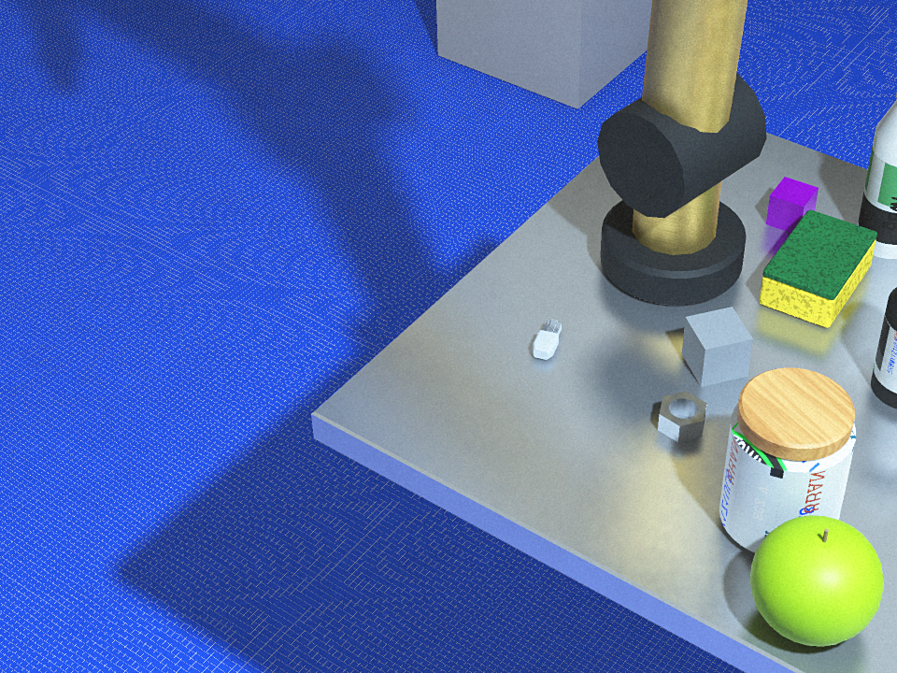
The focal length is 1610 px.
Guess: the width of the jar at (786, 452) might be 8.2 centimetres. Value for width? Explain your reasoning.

Depth ~ 104.4 cm
Opposite edges: (727, 453), (848, 469)
Apparent span = sqrt((848 - 727)**2 + (469 - 453)**2) = 122 px
Real span = depth * apparent span / focal length = 104.4 * 122 / 1610 = 7.9 cm
